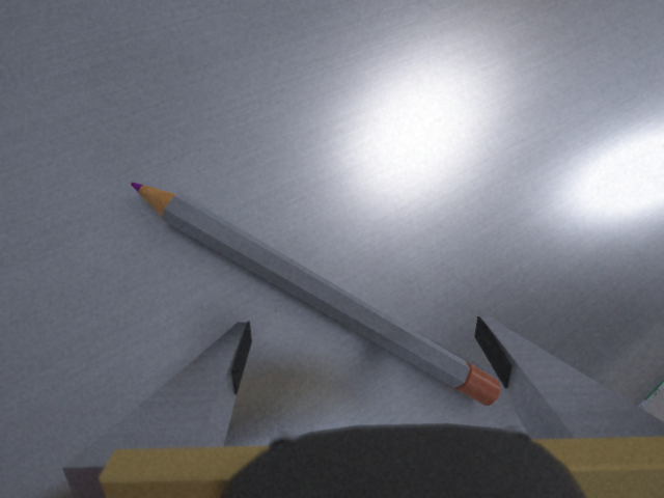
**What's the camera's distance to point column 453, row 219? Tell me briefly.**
Roughly 6.5 inches.

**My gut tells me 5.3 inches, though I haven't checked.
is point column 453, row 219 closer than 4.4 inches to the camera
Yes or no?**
No

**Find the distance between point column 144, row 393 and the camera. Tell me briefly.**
Estimated at 4.8 inches.

